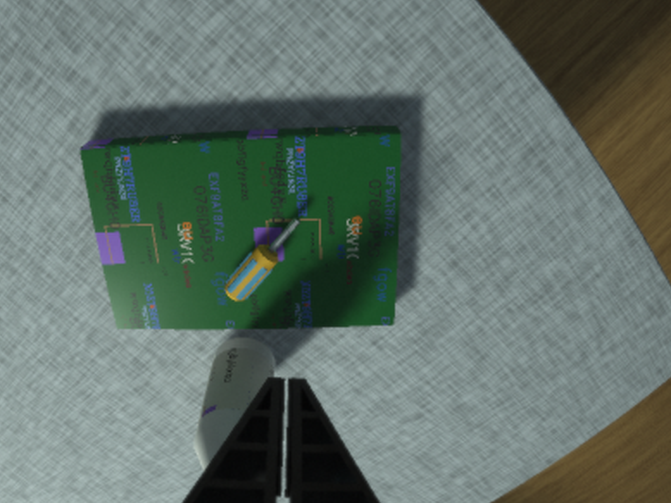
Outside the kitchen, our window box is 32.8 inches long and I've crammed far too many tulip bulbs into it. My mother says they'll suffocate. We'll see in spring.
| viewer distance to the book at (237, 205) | 14.9 inches |
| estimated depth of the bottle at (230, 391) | 15.5 inches |
